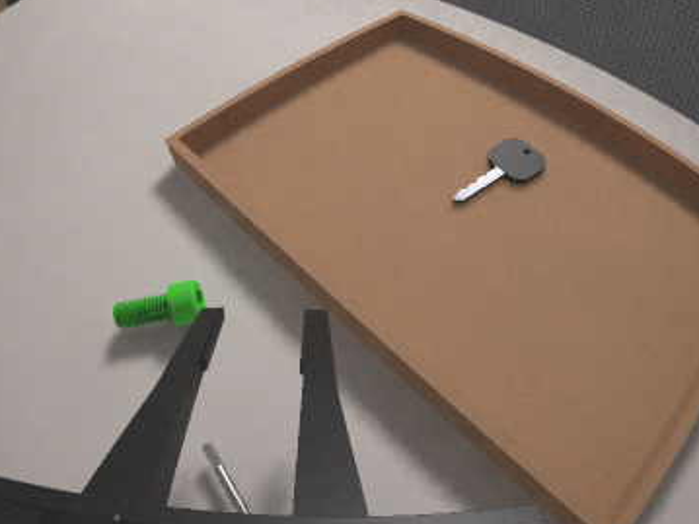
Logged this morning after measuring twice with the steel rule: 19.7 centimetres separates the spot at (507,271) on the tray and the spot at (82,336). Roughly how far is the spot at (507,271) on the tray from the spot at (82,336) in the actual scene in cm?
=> 19.7
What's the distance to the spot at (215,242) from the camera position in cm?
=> 23.1
